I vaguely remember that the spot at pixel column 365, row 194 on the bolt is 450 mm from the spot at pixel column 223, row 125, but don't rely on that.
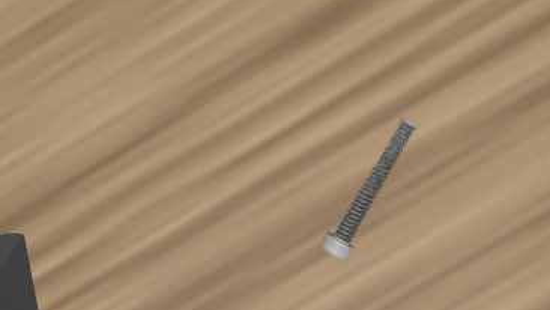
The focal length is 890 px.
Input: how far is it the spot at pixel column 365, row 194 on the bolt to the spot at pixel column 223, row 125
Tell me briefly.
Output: It's about 24 mm.
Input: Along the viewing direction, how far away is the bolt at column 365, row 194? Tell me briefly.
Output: Roughly 129 mm from the viewpoint.
